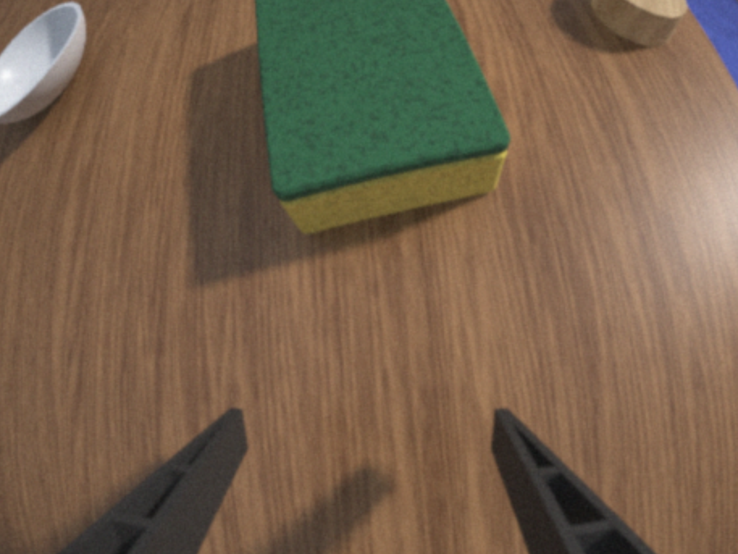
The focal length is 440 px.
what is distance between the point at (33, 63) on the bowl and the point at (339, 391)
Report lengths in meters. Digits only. 0.289
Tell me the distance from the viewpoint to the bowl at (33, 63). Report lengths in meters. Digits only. 0.205
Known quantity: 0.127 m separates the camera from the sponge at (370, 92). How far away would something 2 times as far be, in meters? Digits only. 0.254
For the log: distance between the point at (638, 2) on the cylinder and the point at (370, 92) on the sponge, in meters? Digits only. 0.139
